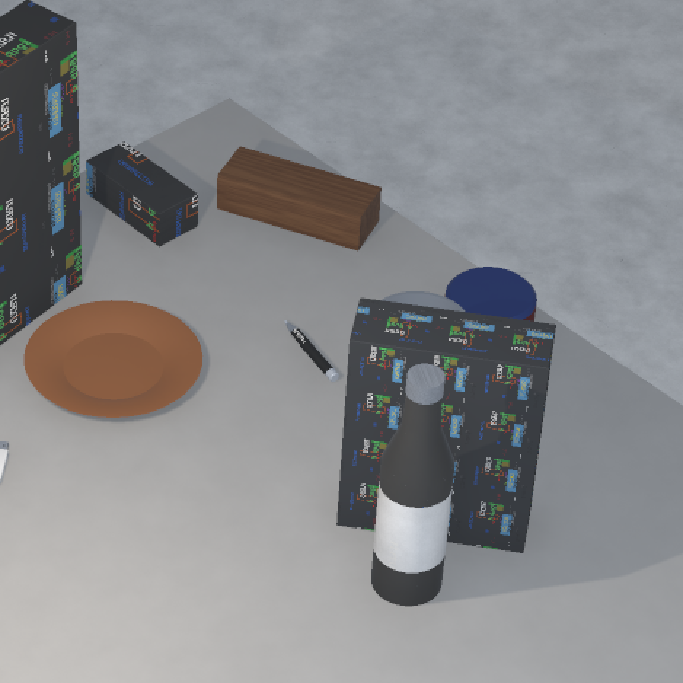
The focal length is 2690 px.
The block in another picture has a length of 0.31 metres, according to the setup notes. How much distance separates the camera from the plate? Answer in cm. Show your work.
Real span ≈ 16.3 cm
Edge pixels: (24, 358), (201, 358)
Span in the image = 201 − 24 = 177 px
Distance from the camera = focal length × real span / span in the image = 2690 × 16.3 / 177 = 247.7 cm
